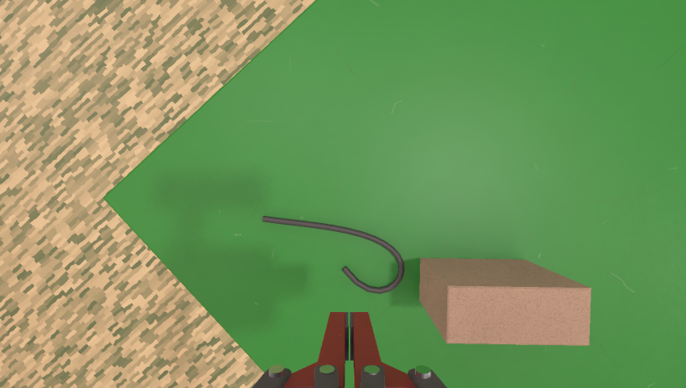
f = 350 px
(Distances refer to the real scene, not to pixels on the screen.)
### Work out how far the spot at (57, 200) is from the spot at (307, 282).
114.2 cm

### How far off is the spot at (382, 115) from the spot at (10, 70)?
131.4 cm

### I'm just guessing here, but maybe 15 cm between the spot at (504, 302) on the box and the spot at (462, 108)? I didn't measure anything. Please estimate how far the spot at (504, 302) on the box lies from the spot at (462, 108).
14.6 cm

